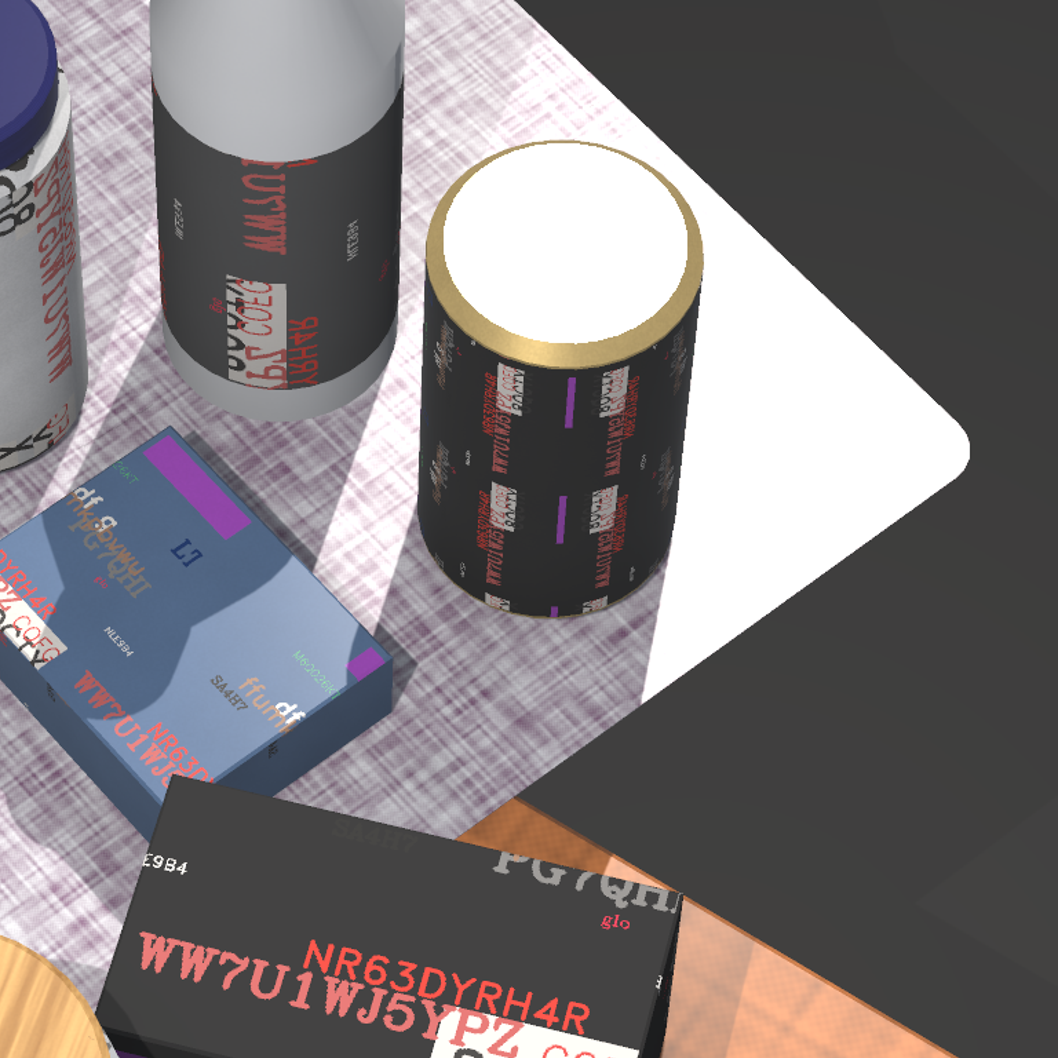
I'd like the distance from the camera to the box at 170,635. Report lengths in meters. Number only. 1.27
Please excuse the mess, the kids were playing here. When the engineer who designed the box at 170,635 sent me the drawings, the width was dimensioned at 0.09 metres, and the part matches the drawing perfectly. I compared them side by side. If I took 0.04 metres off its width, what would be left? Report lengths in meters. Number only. 0.05
